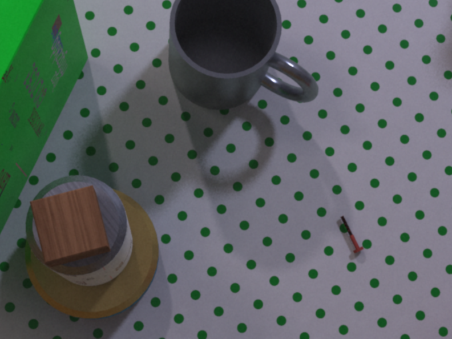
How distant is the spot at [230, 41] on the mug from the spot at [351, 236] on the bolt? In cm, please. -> 15.9
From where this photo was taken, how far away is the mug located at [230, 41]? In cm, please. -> 80.3
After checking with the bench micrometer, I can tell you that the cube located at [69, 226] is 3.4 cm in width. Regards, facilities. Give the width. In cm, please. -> 3.4
